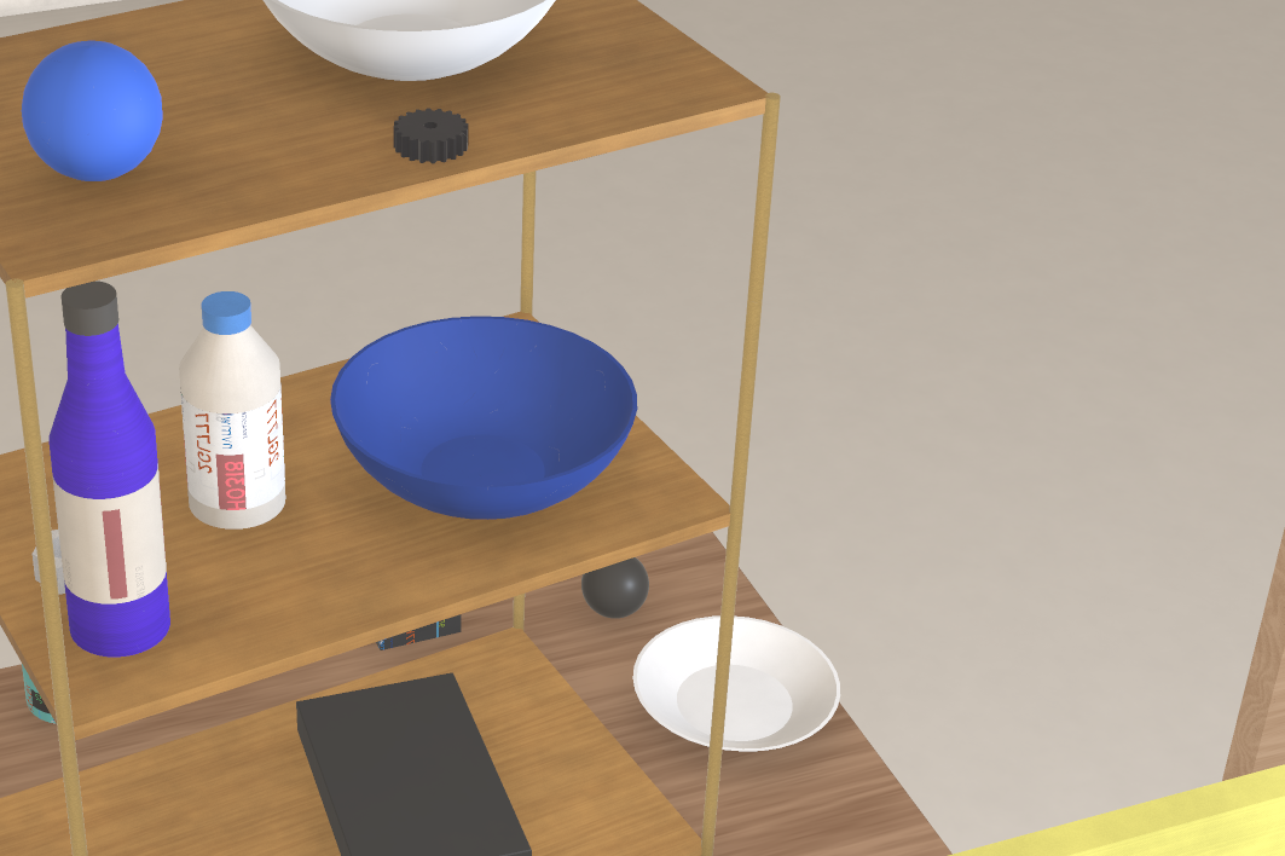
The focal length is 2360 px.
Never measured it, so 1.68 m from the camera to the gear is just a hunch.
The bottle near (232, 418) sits 1.44 m from the camera.
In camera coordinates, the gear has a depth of 1.28 m.
